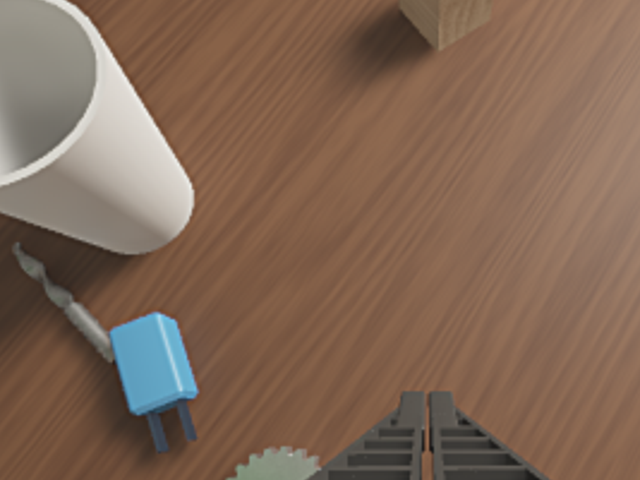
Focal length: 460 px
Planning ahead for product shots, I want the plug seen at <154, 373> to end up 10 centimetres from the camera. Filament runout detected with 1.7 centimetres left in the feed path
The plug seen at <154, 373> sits 20.8 centimetres from the camera.
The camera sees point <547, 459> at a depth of 17.1 centimetres.
